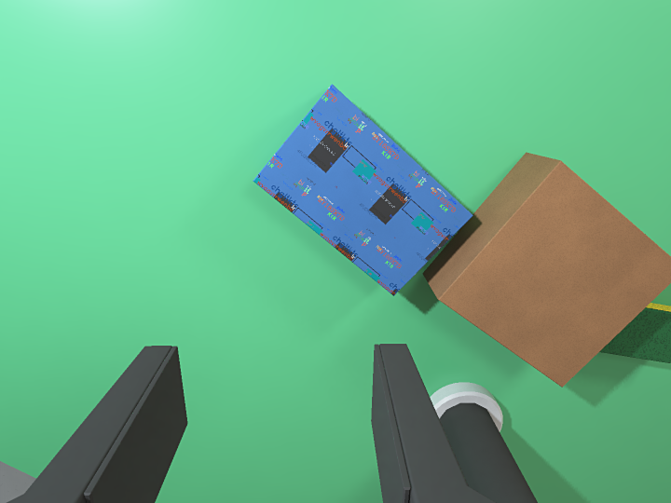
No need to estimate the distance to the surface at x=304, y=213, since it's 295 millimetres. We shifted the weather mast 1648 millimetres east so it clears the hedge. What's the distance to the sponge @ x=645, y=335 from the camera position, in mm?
Roughly 351 millimetres.
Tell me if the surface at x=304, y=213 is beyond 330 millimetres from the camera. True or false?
False.
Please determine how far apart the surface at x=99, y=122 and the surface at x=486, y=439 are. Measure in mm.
Roughly 364 millimetres.
